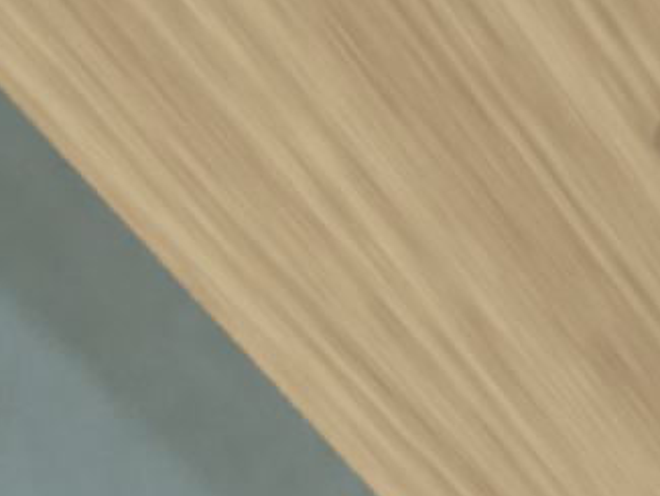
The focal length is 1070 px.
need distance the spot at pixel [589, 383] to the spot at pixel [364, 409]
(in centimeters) Close to 8.5 centimetres.
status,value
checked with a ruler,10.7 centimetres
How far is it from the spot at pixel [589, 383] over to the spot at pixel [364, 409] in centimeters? No need to estimate: it's 10.7 centimetres.
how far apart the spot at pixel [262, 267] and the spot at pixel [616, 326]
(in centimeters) 16.1 centimetres
